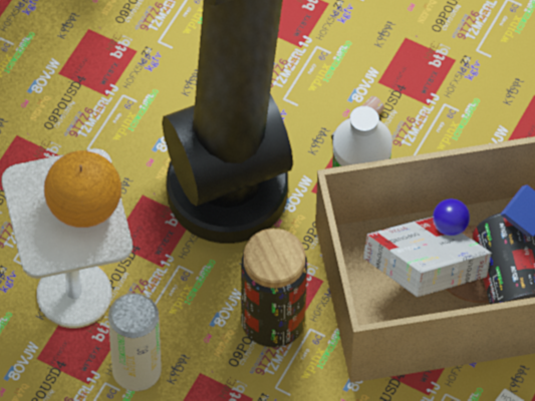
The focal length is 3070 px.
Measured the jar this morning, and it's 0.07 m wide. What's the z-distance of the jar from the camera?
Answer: 3.27 m.
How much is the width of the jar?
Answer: 0.07 m.
